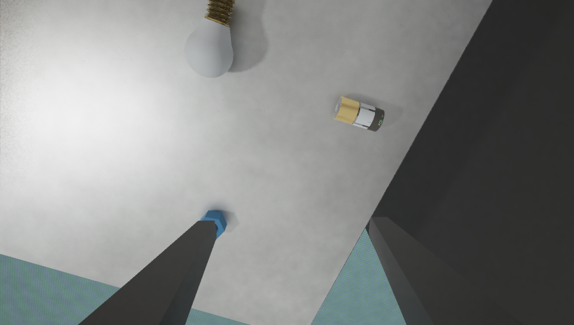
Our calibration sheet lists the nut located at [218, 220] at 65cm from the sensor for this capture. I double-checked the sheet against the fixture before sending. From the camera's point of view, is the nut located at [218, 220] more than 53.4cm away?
yes
